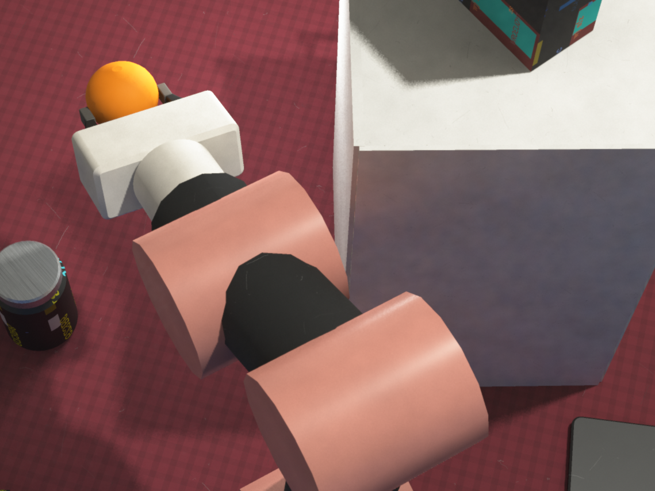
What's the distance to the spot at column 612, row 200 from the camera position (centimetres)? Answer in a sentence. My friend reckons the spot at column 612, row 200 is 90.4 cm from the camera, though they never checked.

The camera sees the spot at column 612, row 200 at a depth of 110.7 cm.

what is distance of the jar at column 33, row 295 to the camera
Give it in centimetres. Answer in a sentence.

The jar at column 33, row 295 sits 134 cm from the camera.

